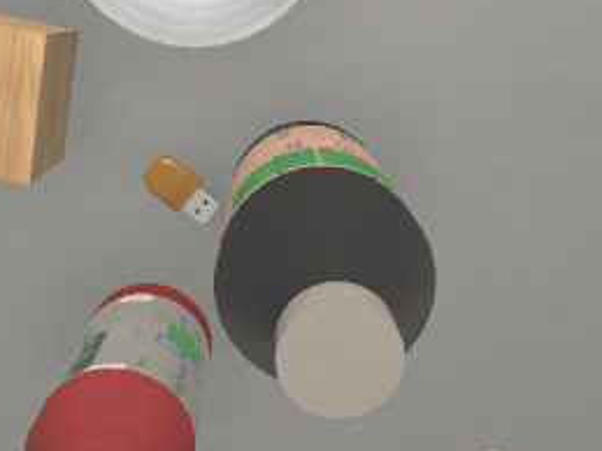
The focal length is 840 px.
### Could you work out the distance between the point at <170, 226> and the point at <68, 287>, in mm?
I get 54 mm.

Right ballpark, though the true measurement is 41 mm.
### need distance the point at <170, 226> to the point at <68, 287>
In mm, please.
41 mm

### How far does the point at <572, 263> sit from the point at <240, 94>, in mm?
I get 124 mm.

